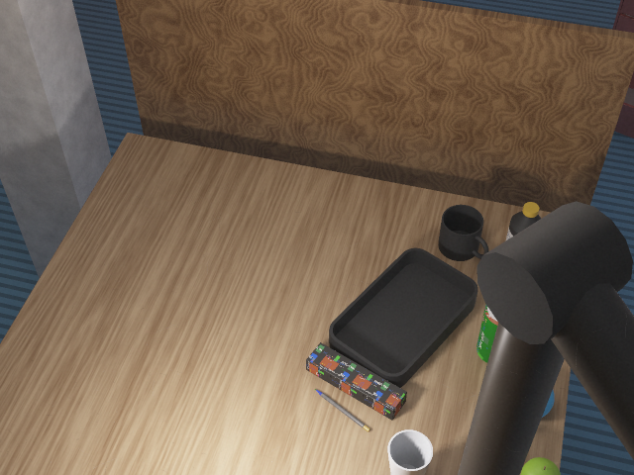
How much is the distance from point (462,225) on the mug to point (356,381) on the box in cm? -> 45.8 centimetres
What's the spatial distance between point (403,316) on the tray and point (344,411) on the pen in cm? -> 24.7 centimetres
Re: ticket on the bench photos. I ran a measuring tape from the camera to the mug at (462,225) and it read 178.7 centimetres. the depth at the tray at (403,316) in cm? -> 166.6 centimetres
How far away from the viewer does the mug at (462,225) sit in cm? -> 178.7 centimetres
